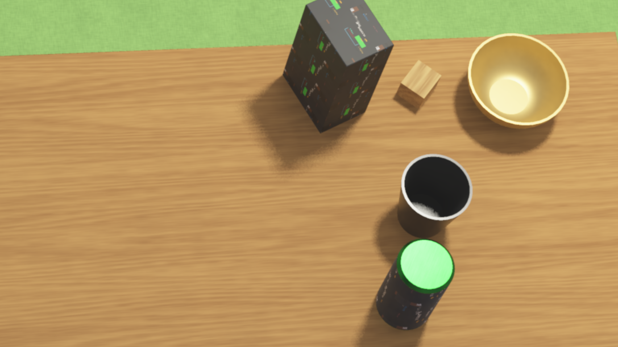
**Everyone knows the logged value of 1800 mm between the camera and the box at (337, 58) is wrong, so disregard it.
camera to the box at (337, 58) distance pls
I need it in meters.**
2.12

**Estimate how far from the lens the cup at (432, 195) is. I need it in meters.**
2.24

